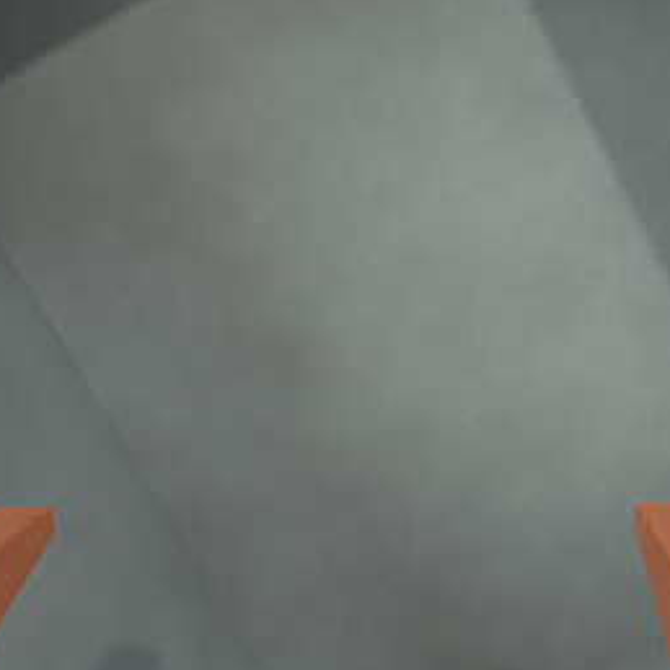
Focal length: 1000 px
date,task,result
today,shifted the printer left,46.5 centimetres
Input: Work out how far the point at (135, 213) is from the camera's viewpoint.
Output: 23.9 centimetres
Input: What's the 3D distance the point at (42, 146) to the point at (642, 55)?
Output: 13.9 centimetres
